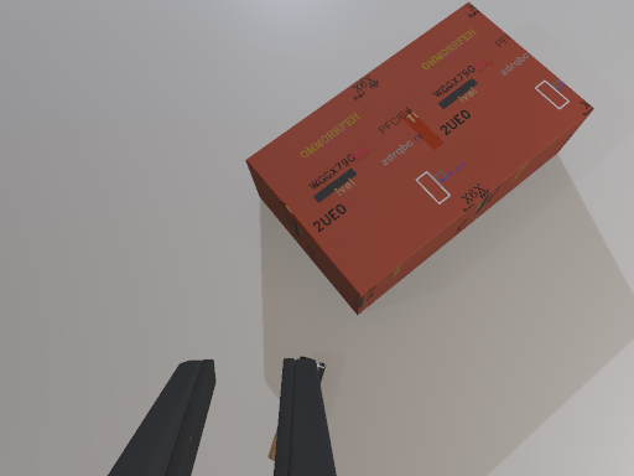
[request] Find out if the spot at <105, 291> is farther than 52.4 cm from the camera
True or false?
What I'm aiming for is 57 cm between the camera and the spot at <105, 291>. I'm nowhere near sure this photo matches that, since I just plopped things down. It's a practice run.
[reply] False
